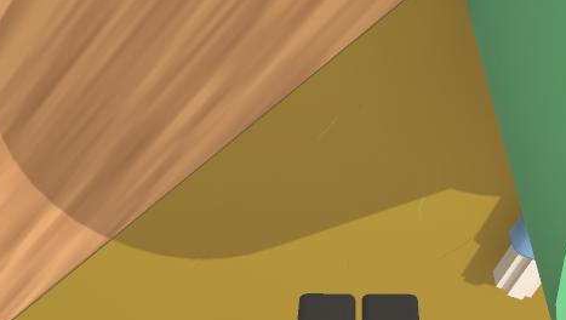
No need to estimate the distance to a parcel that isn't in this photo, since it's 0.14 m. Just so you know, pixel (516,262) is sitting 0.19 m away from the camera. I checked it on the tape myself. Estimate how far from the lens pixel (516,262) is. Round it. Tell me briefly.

It's 0.19 m.

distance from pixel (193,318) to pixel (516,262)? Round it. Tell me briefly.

It comes to 0.09 m.

